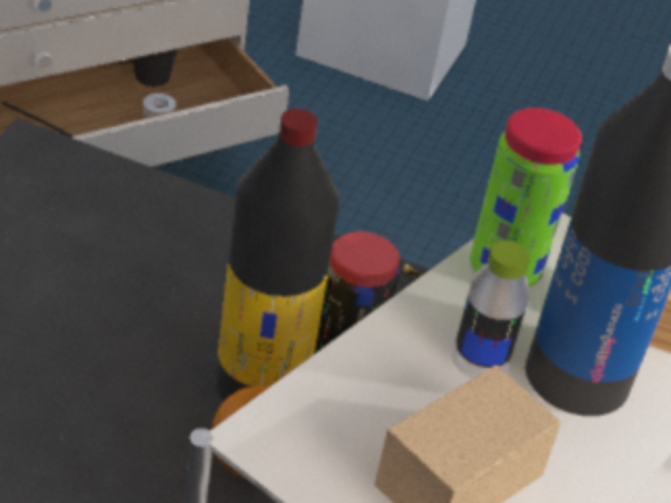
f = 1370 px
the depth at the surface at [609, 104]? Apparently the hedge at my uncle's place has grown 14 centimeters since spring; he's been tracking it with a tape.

294.1 centimeters.

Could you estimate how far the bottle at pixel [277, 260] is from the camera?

115.2 centimeters.

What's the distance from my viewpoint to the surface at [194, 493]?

103.1 centimeters.

